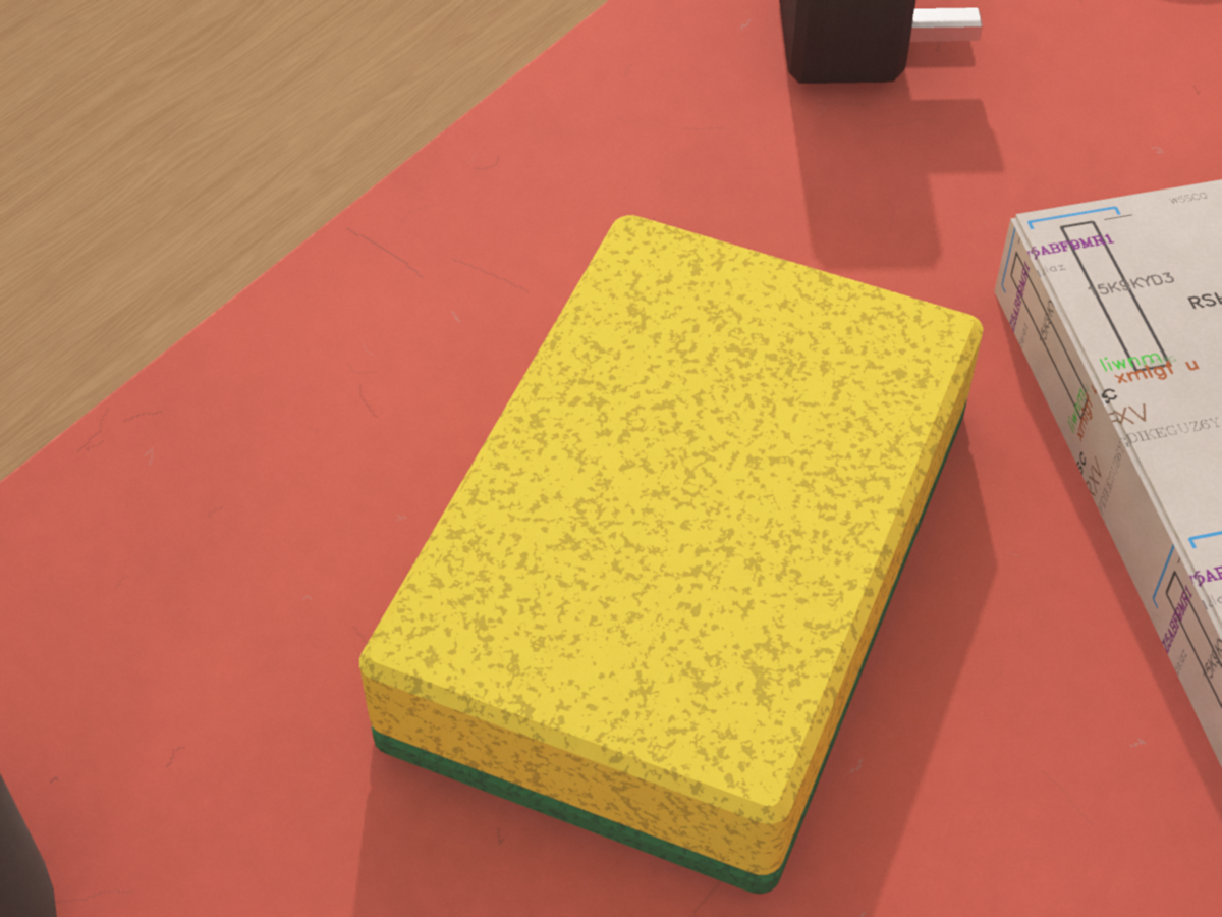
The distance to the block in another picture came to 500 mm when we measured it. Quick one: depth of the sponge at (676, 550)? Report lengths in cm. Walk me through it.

Real size ≈ 7.6 cm
Edges: (478, 455), (884, 616)
Size in the image = √((884 − 478)² + (616 − 455)²) = 437 px
Focal length ≈ 1960 px
Distance from the camera = focal length × real size / size in the image = 1960 × 7.6 / 437 = 34.1 cm
